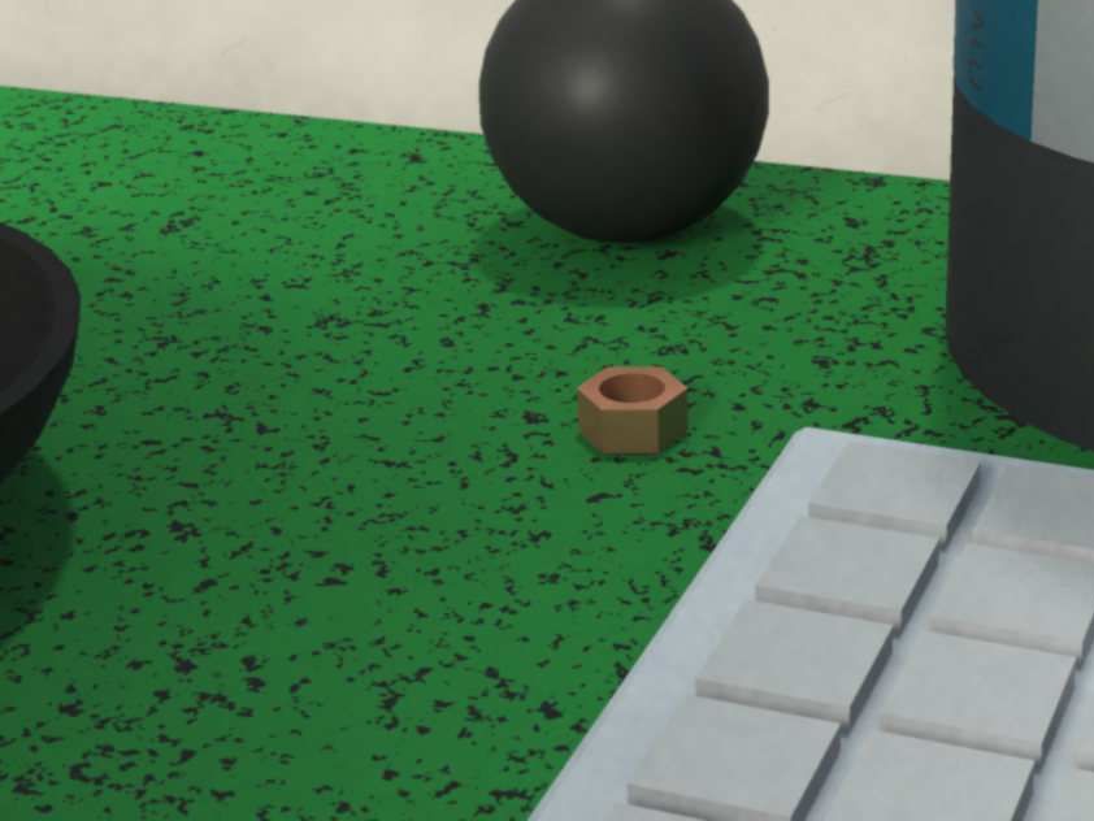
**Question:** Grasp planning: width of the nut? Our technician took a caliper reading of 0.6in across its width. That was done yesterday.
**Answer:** 0.6in.

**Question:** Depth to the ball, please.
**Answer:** About 15.2in.

